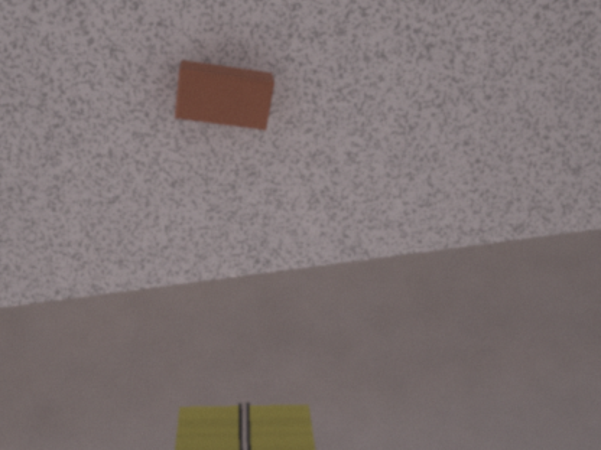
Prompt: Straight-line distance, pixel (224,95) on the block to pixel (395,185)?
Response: That's roughly 14.9cm.

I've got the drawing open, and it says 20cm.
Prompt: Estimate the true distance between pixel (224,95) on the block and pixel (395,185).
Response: The stated value is 20cm.

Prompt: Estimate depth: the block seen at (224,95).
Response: It's 51.4cm away.

